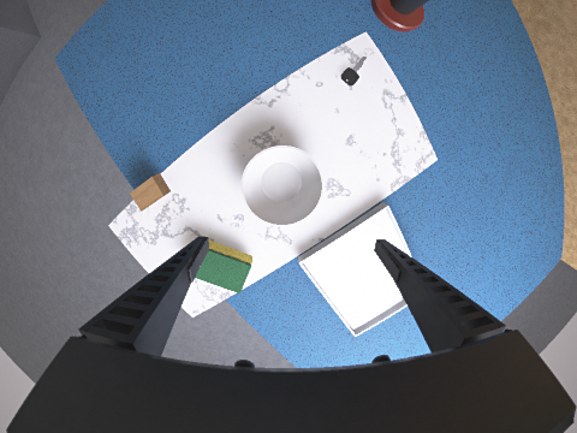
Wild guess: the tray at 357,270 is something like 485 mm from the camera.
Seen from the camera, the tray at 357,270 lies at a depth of 435 mm.
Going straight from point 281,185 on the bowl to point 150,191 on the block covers 196 mm.
